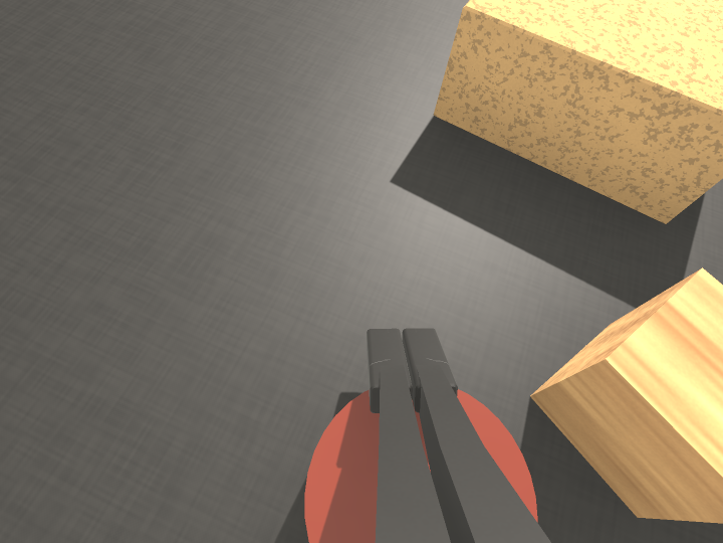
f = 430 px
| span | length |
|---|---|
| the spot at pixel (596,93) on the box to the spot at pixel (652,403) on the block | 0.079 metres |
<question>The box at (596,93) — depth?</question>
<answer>0.11 metres</answer>
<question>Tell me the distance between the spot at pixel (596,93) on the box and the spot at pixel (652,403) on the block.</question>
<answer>0.079 metres</answer>
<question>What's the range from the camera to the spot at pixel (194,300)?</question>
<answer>0.107 metres</answer>
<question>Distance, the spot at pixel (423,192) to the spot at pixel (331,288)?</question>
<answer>0.042 metres</answer>
